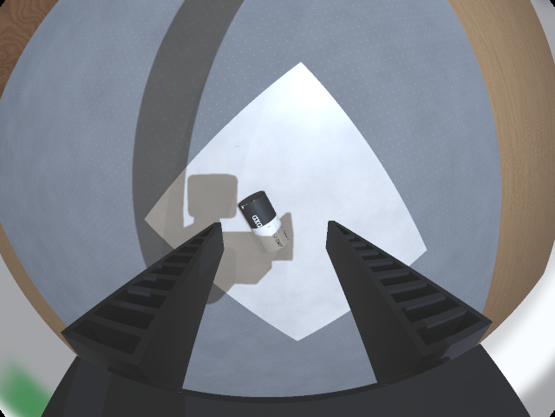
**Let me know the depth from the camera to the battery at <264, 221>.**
approx. 17.6cm

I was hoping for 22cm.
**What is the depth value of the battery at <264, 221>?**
approx. 17.6cm

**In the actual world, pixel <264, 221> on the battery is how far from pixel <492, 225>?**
approx. 37.2cm

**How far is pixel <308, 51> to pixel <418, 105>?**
approx. 12.4cm

